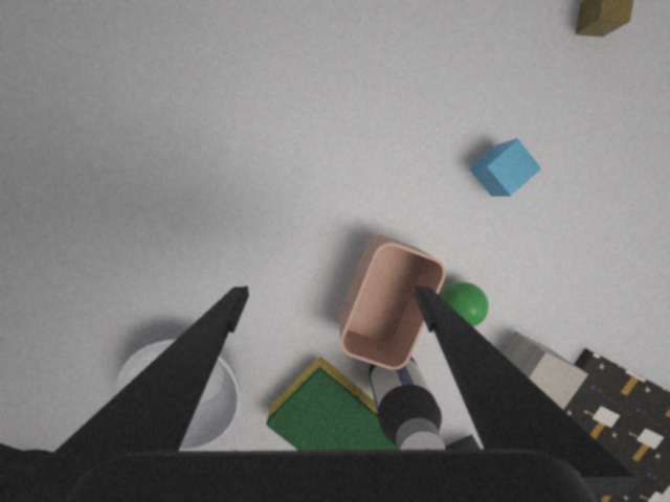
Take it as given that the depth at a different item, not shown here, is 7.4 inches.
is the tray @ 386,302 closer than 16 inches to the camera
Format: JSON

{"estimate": true}

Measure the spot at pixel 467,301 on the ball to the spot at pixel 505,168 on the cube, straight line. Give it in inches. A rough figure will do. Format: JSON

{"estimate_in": 4}

